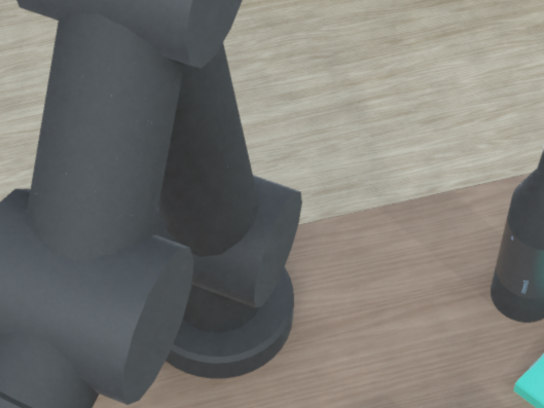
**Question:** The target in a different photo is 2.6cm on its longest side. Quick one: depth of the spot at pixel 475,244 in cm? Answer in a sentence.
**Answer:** I'd estimate 152.7 centimetres.

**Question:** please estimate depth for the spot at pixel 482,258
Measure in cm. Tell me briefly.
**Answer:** About 151.8 centimetres.

